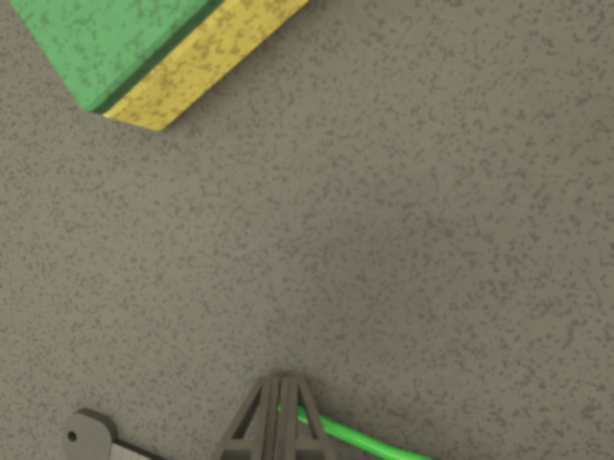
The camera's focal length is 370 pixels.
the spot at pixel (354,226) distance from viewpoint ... 108 millimeters
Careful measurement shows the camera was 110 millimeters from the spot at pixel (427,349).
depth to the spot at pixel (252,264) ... 120 millimeters
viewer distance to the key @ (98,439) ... 135 millimeters
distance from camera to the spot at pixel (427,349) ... 110 millimeters
